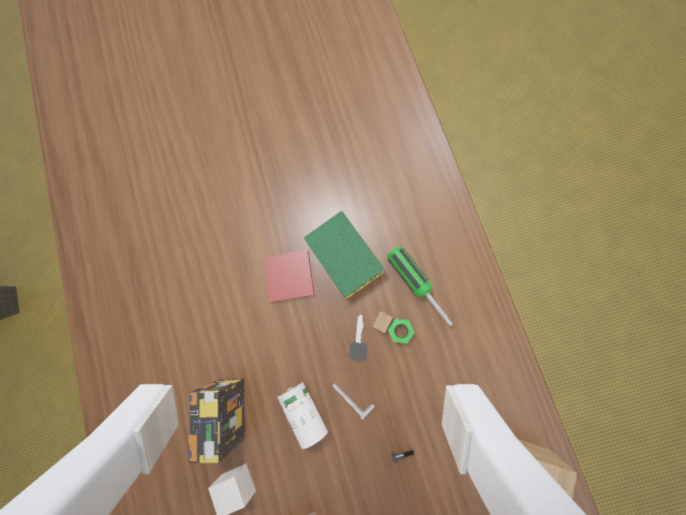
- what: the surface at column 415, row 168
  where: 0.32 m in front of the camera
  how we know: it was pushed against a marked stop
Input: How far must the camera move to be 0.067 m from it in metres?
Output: It works out to 0.253 m.
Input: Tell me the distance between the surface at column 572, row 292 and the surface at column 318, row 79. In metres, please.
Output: 0.778 m
